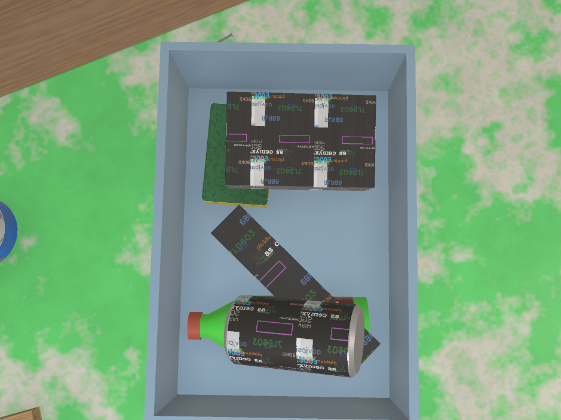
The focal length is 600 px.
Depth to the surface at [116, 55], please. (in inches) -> 29.2 in
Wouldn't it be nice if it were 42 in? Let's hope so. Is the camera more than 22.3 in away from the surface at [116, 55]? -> Yes
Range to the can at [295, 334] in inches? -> 21 in
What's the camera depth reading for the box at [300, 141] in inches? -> 24.8 in
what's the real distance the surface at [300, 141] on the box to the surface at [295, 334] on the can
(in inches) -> 8.2 in
